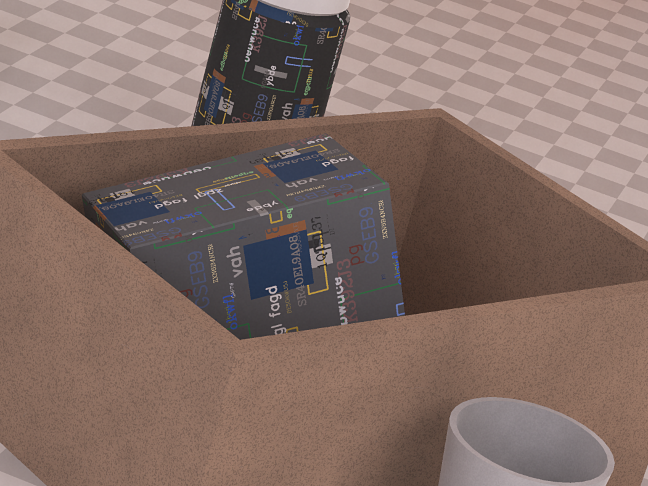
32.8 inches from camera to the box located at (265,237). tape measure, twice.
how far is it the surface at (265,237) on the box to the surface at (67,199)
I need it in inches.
about 3.4 inches
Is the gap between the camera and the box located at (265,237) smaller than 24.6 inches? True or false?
false
